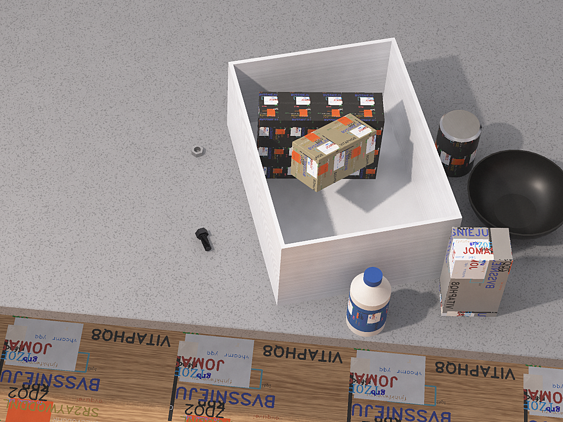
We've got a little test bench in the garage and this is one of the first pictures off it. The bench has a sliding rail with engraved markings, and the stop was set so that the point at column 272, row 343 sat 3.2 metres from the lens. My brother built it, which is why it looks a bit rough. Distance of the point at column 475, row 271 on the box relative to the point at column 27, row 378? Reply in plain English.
Measured in 3D, the distance from the point at column 475, row 271 on the box to the point at column 27, row 378 is 1.17 metres.
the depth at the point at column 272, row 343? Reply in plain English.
The distance from the camera to the point at column 272, row 343 is 3.2 metres.
